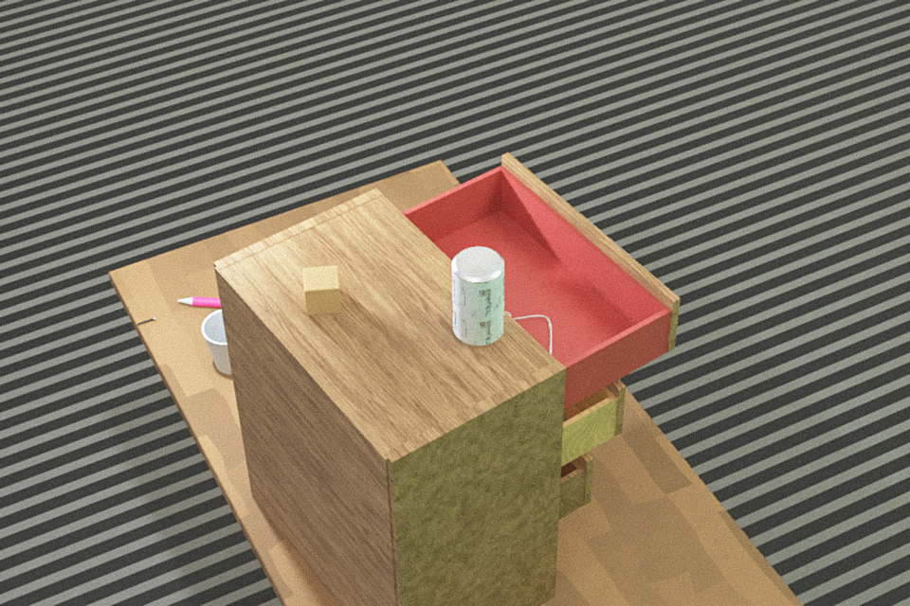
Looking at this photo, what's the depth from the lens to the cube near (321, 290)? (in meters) approx. 2.1 m
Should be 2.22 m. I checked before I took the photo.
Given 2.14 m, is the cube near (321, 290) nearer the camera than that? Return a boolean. false
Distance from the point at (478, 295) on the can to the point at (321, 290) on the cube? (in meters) approx. 0.23 m
